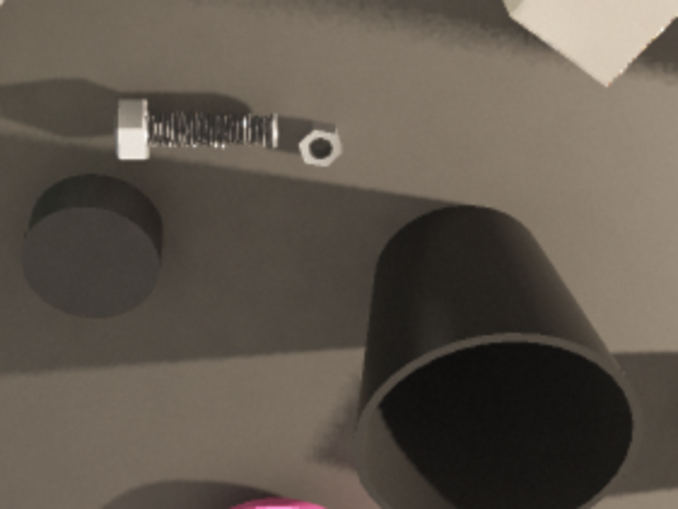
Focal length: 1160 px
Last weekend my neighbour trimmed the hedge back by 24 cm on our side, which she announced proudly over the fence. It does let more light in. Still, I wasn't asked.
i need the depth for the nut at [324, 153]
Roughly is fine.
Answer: roughly 39 cm
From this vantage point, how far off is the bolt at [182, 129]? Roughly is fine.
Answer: roughly 37 cm
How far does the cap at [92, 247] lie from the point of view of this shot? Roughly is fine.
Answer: roughly 39 cm
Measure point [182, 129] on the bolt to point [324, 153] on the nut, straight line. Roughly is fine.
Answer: roughly 5 cm
